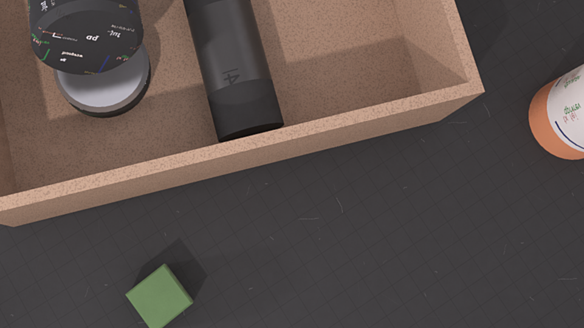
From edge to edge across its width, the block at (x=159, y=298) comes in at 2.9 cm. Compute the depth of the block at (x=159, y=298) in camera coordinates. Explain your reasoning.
True size ≈ 2.9 cm (from the question)
Opposite edges: (139, 314), (179, 282)
Size in pixels = √((179 − 139)² + (314 − 282)²) = 51 px
Focal length ≈ 770 px
Depth = focal length × true size / size in pixels = 770 × 2.9 / 51 = 43.8 cm
